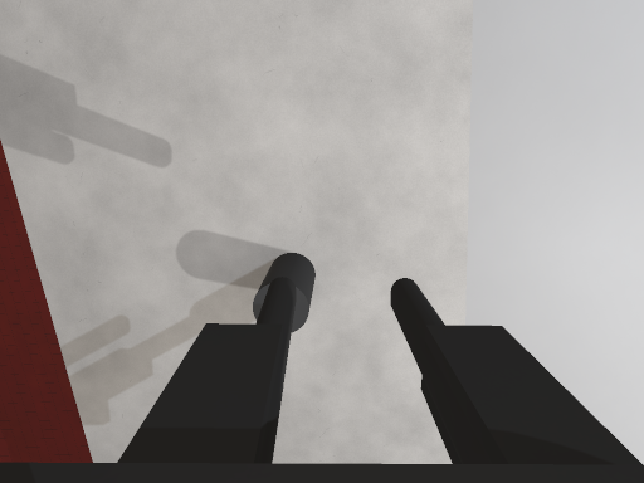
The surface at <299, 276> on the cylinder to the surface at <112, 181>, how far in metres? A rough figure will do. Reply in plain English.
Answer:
The surface at <299, 276> on the cylinder and the surface at <112, 181> are 0.15m apart.
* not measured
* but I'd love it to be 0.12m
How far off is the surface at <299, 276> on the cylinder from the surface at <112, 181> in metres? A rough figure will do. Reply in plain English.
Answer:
The Euclidean distance from the surface at <299, 276> on the cylinder to the surface at <112, 181> measures 0.15m.
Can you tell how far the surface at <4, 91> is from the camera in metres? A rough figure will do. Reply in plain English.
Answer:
The camera depth at the surface at <4, 91> is 0.26m.
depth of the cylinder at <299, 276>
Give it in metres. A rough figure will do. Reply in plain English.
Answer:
Relative to the camera, the cylinder at <299, 276> sits at a depth of 0.24m.
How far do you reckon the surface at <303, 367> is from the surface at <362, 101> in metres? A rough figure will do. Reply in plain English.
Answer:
The surface at <303, 367> and the surface at <362, 101> are 0.2m apart.
